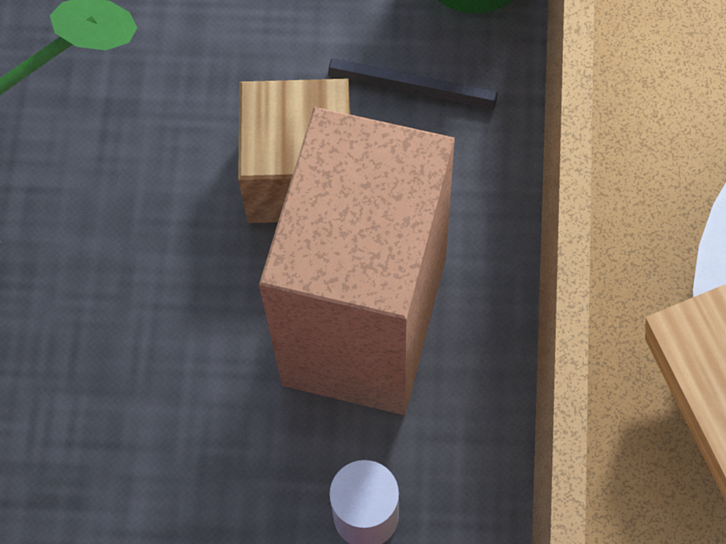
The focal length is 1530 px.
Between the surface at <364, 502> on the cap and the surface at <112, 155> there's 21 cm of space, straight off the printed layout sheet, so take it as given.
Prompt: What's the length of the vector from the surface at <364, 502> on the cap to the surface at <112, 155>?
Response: 21 cm

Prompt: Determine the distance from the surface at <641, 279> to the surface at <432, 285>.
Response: 10 cm

